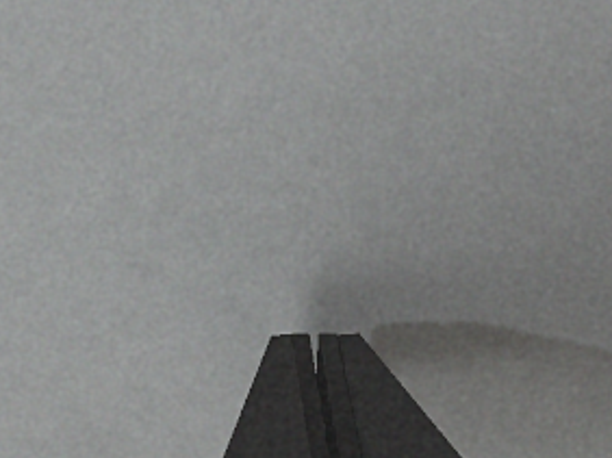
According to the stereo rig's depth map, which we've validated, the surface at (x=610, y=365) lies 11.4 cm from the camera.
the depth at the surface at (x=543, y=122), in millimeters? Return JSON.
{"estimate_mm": 92}
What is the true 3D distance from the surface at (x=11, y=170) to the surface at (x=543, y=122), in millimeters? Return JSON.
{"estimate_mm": 56}
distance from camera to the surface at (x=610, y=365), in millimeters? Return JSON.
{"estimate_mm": 114}
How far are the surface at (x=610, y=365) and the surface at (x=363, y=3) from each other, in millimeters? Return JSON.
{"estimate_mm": 59}
